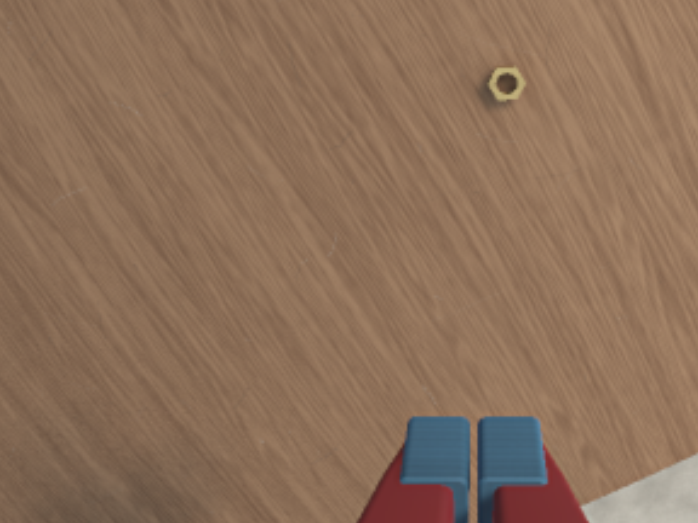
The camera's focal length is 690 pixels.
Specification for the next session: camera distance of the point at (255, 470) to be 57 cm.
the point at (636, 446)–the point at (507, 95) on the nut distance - 22.7 cm
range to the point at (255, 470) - 42.8 cm
